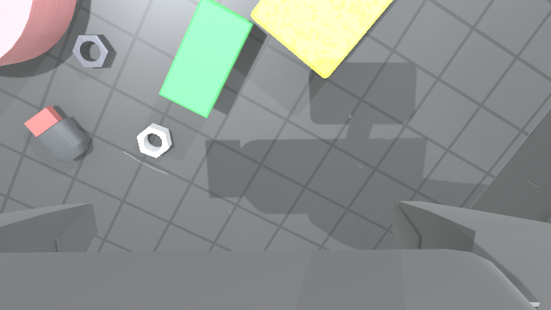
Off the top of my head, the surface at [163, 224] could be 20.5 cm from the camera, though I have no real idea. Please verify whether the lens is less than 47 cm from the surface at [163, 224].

yes

